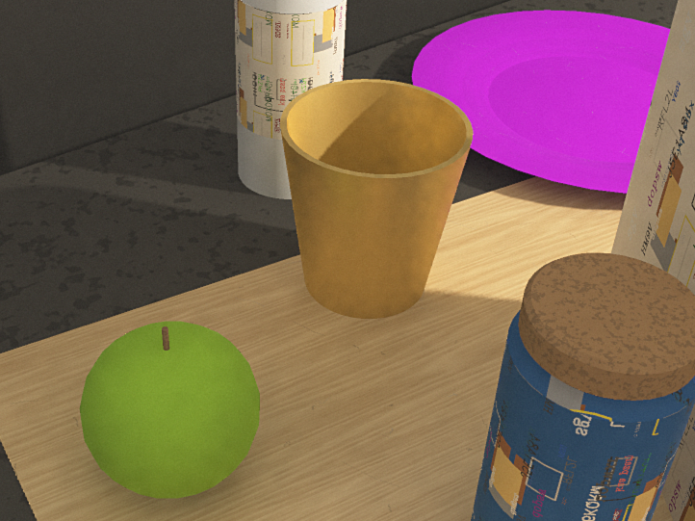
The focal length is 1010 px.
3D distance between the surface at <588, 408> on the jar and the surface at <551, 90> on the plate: 42.7 cm.
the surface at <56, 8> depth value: 67.3 cm.
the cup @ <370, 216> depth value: 45.6 cm.
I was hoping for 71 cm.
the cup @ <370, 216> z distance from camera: 45.6 cm.
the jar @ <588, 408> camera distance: 31.2 cm.
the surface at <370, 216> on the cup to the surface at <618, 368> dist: 17.8 cm.
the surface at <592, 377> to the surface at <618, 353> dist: 1 cm.
